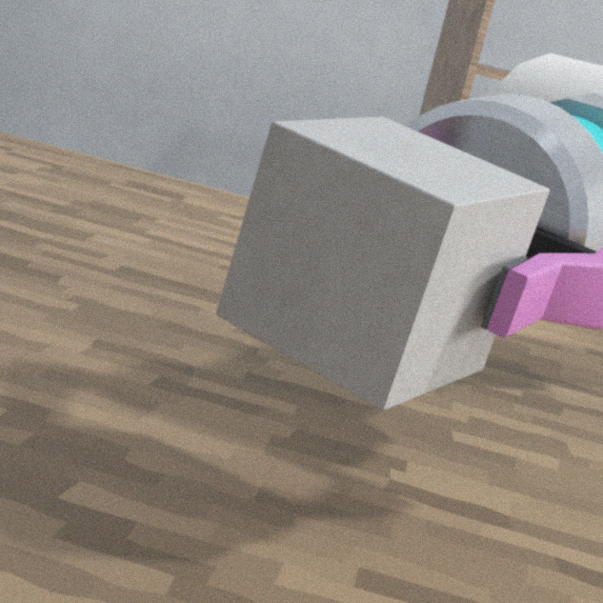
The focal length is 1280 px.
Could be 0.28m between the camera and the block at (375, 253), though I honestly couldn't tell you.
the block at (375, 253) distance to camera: 0.32m.
